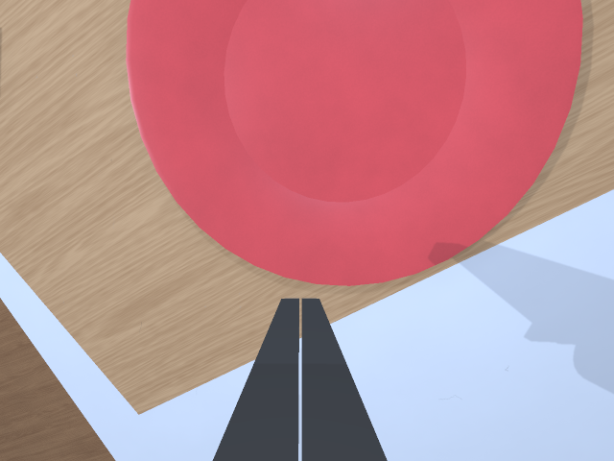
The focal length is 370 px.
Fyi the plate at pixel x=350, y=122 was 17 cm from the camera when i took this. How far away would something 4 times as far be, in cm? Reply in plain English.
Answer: That comes to 68 cm.
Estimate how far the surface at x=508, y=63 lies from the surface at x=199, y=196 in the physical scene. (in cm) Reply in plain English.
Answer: In the real scene, the surface at x=199, y=196 and the surface at x=508, y=63 are separated by 14.6 cm, point to point.
